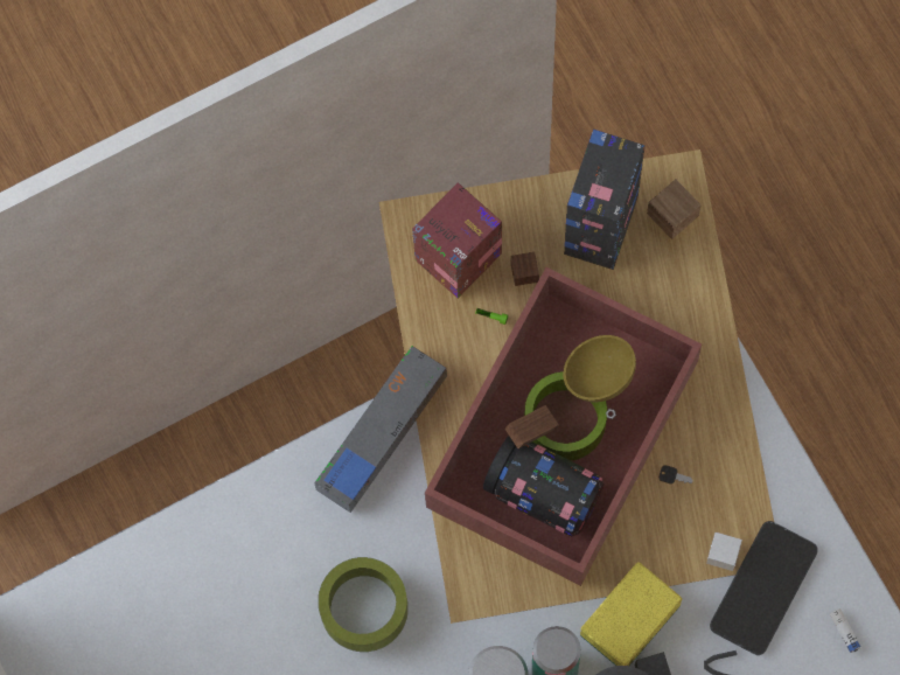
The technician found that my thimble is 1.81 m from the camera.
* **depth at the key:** 3.41 m
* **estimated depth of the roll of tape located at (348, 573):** 3.35 m
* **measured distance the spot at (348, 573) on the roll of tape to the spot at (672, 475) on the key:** 0.39 m
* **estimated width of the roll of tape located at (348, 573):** 0.1 m
